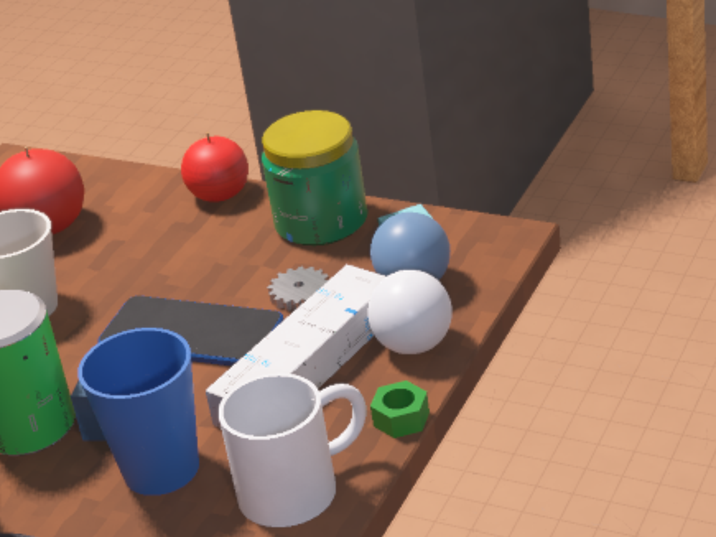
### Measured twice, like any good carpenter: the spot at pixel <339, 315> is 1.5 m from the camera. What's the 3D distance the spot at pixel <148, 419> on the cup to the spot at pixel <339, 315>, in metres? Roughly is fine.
about 0.2 m

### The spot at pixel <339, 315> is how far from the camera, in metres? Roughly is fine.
1.5 m

